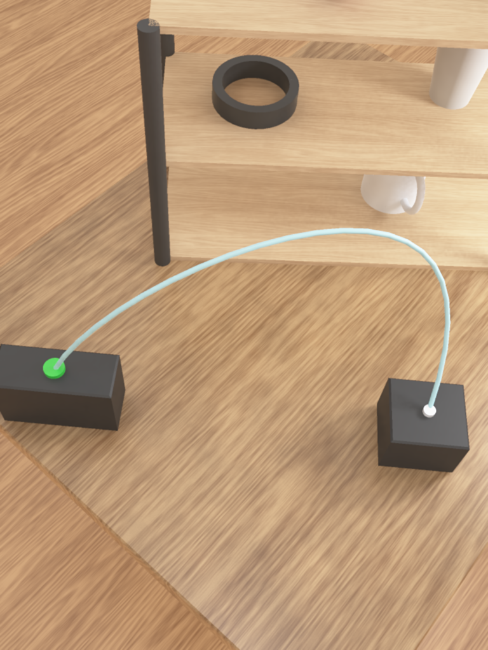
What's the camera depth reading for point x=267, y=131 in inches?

32.6 inches.

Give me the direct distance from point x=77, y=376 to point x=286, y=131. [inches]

13.9 inches.

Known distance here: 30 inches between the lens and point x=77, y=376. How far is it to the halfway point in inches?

15 inches.

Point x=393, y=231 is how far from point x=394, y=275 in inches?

2.7 inches.

